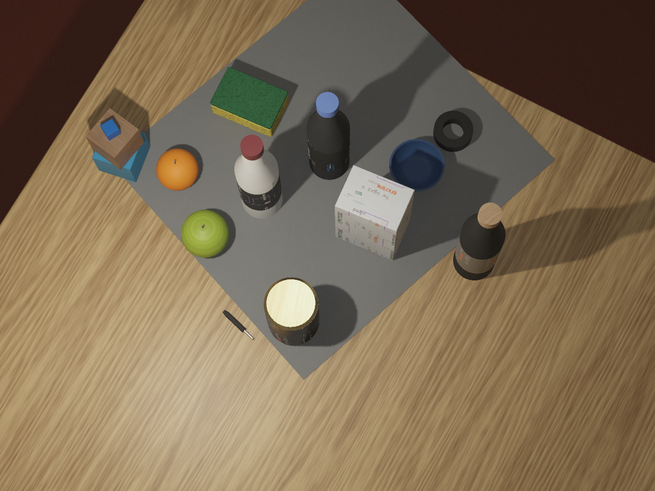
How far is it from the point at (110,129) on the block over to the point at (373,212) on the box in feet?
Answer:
1.3ft
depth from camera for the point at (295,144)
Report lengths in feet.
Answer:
6.5ft
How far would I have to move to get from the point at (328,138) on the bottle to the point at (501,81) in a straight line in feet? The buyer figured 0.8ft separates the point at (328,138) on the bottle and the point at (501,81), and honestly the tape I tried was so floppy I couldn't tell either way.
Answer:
4.2ft
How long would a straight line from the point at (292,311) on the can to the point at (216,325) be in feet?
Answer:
0.5ft
